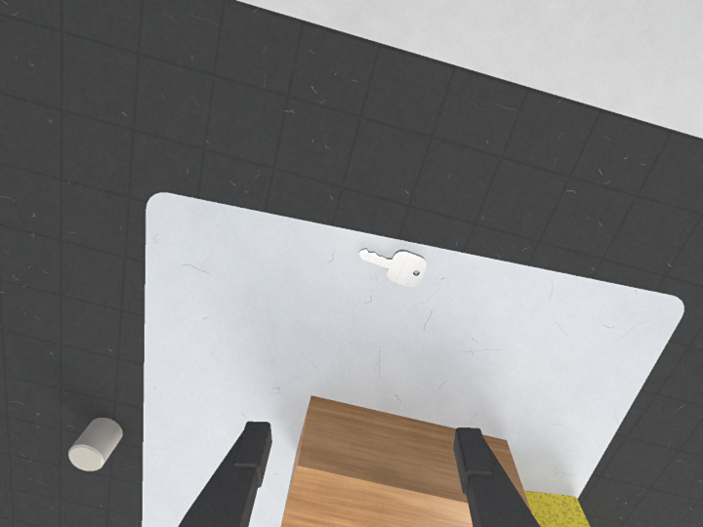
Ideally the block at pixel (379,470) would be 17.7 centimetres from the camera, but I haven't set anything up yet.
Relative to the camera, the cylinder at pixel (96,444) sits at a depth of 32.2 centimetres.
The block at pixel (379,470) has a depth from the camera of 28 centimetres.
